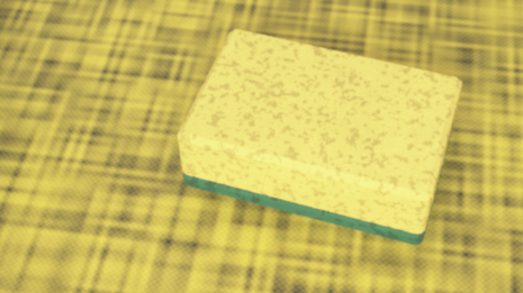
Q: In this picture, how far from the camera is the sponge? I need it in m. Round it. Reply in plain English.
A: Seen from the camera, the sponge lies at a depth of 0.31 meters.
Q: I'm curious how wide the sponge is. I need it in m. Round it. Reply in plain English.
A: The span of the sponge from edge to edge is 0.06 meters.
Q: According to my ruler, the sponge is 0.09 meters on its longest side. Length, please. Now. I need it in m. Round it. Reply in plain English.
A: The longest visible dimension of the sponge is 0.09 meters.
